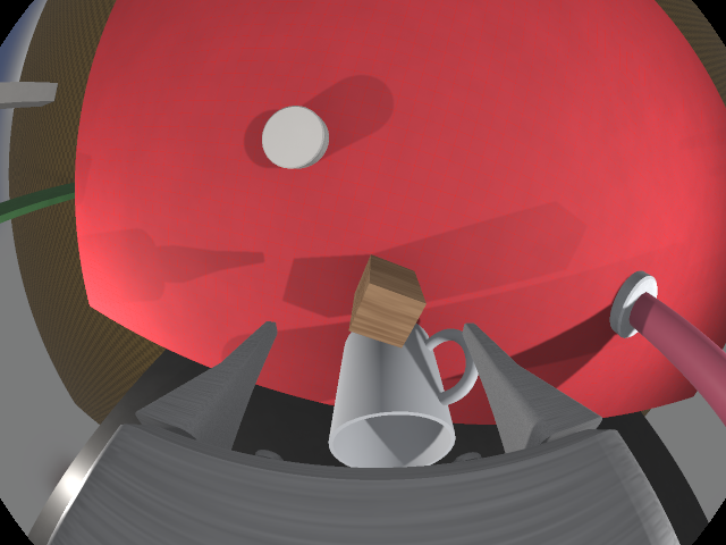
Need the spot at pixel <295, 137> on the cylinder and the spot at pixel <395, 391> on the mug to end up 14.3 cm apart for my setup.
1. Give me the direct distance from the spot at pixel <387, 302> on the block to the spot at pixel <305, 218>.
about 9.6 cm
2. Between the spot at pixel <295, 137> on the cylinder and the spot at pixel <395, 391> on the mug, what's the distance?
about 17.9 cm
